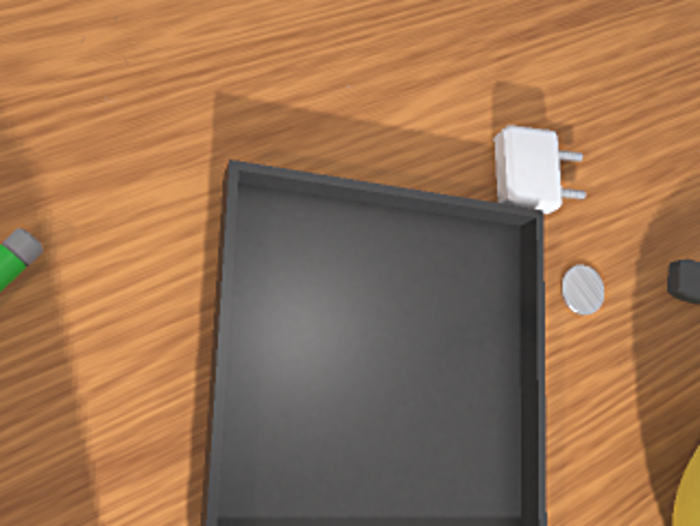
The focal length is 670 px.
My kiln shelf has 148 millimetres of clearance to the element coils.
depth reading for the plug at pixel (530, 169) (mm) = 315
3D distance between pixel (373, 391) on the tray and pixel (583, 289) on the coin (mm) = 120
